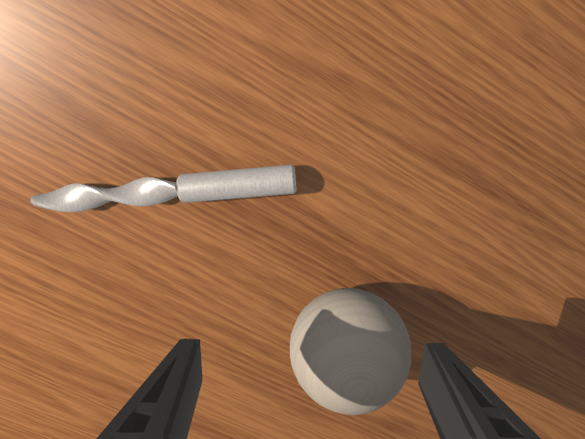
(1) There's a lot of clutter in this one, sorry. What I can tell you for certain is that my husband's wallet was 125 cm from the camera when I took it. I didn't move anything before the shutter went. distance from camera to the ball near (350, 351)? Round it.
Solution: 14 cm
